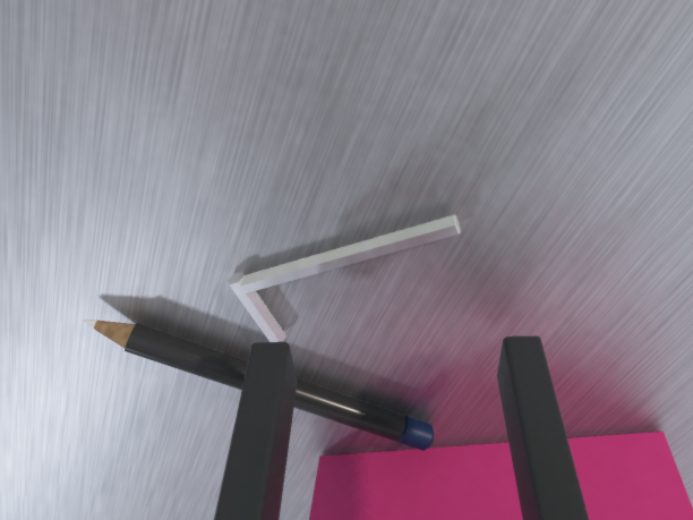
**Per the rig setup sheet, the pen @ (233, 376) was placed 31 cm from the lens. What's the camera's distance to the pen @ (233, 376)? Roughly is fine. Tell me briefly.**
31 cm.

